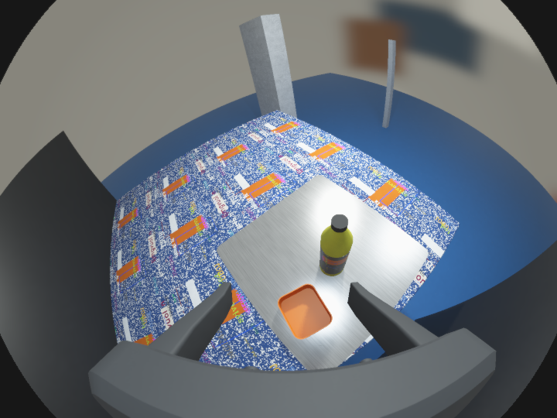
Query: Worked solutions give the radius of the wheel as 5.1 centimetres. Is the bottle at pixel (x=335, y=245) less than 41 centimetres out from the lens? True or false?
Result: True
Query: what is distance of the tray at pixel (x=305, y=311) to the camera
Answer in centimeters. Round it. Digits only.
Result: 39
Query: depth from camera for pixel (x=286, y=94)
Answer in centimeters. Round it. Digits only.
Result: 190
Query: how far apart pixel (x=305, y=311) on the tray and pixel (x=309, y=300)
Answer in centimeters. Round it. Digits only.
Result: 3
